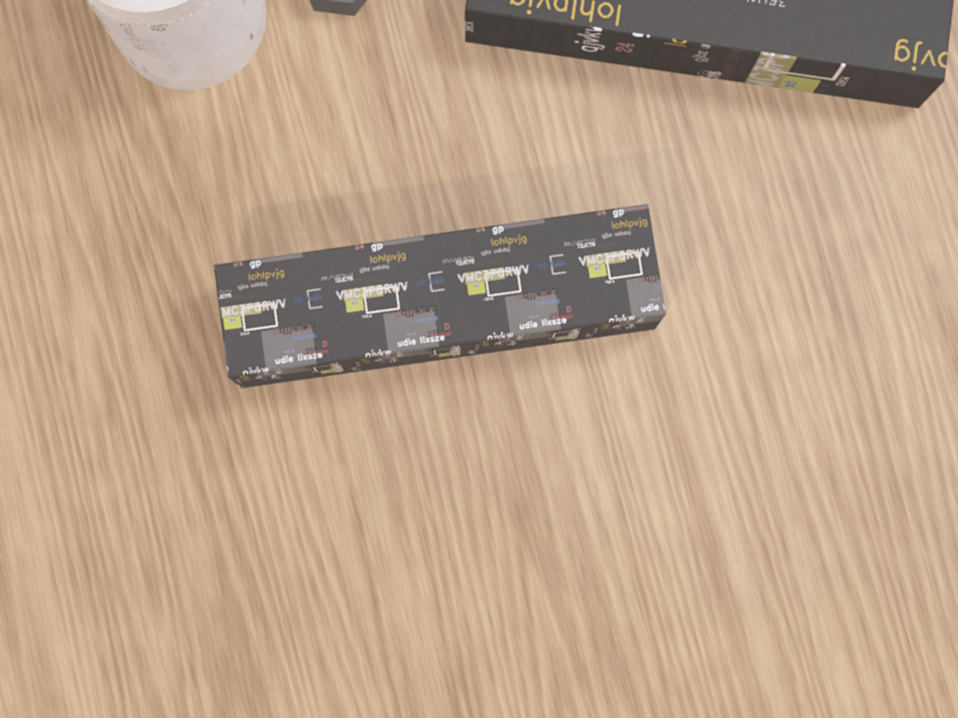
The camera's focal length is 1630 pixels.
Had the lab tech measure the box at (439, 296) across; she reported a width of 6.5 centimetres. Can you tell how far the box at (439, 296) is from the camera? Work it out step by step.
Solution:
Actual size ≈ 6.5 cm (from the question)
Endpoints: (430, 233), (448, 358)
Size in the image = √((448 − 430)² + (358 − 233)²) = 126 px
Depth = focal length × actual size ÷ size in the image = 1630 × 6.5 ÷ 126 = 84.1 cm
